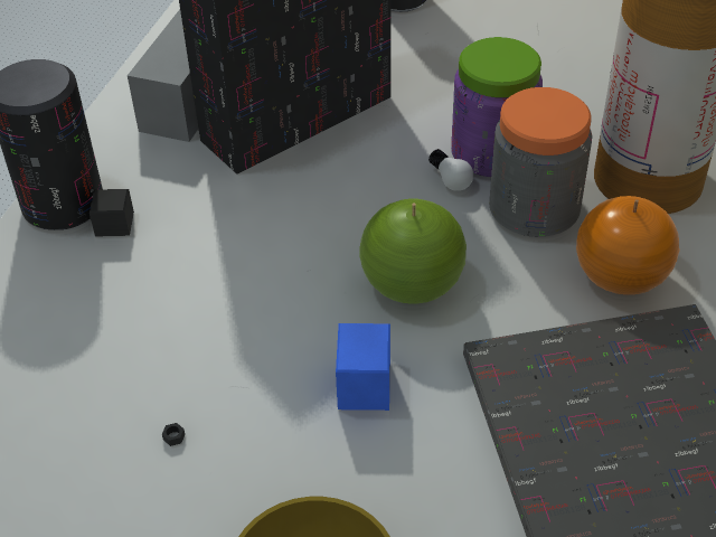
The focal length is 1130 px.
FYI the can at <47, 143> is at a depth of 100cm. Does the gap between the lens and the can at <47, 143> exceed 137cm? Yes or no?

no

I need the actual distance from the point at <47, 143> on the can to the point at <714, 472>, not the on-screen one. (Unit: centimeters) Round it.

approximately 62cm

